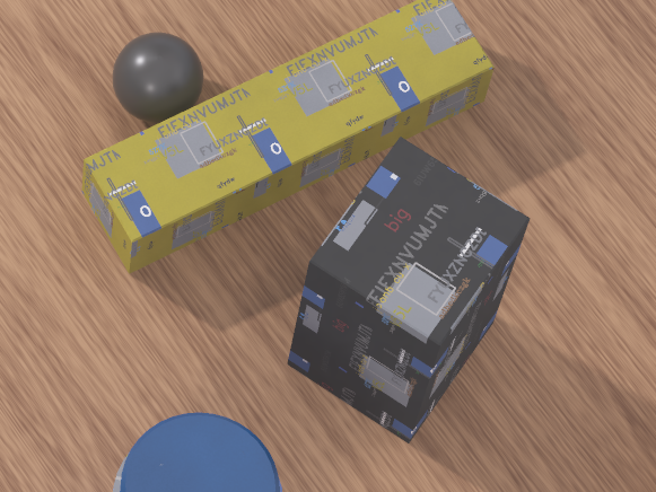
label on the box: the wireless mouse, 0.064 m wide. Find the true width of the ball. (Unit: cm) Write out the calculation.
Depth ≈ 166.9 cm
Edge pixels: (117, 94), (197, 56)
Apparent size = √((197 - 117)² + (94 - 56)²) = 89 px
Focal length ≈ 3590 px
Physical size = depth · apparent size / focal length = 166.9 · 89 / 3590 = 4.1 cm
